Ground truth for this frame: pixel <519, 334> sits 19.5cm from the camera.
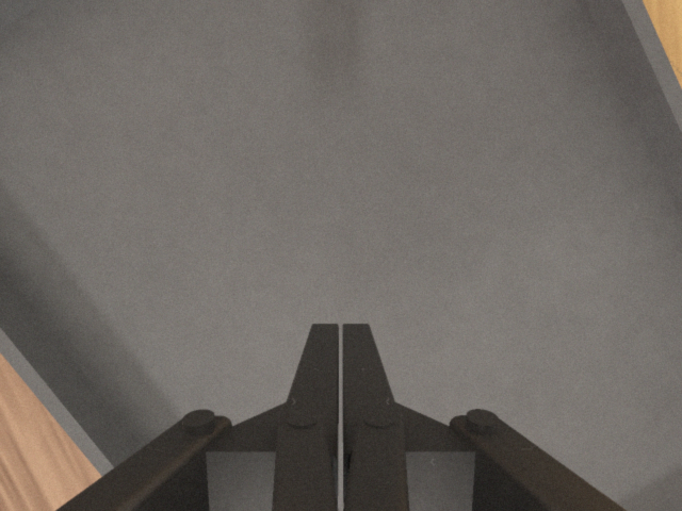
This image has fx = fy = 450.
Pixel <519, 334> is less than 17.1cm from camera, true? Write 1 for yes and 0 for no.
0

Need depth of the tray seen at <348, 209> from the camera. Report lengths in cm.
18.3cm

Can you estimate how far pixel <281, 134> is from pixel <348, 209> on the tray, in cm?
4cm

